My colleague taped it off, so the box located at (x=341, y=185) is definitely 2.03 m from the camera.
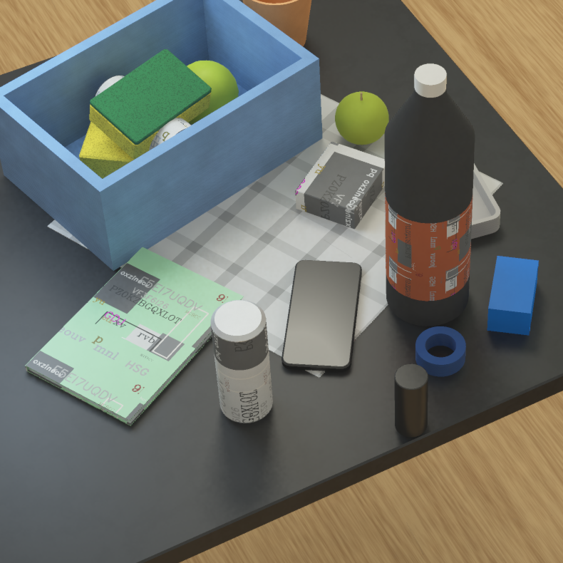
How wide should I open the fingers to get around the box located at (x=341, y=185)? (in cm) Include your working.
Depth = 203.0 cm, as given
Opposite edges: (308, 172), (376, 196)
Apparent span = √((376 − 308)² + (196 − 172)²) = 72 px
Focal length ≈ 1900 px
Real span = depth × apparent span ÷ focal length = 203.0 × 72 ÷ 1900 = 7.7 cm
